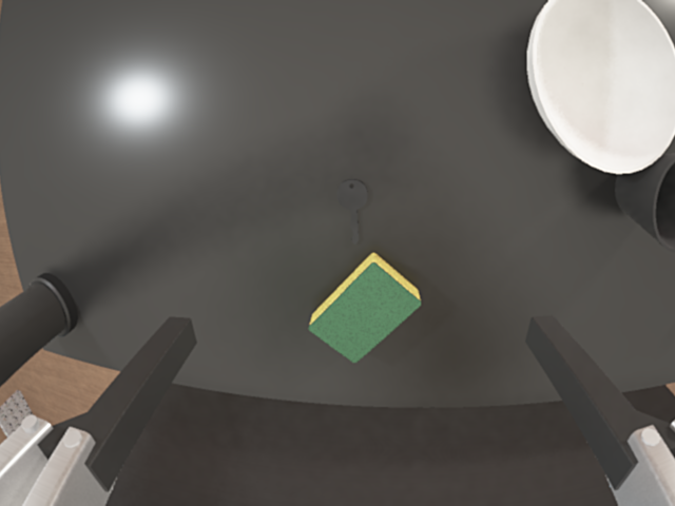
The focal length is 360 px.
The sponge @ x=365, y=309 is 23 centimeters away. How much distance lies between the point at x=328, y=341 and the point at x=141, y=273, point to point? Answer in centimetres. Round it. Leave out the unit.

16

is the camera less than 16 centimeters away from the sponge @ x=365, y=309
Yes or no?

No.

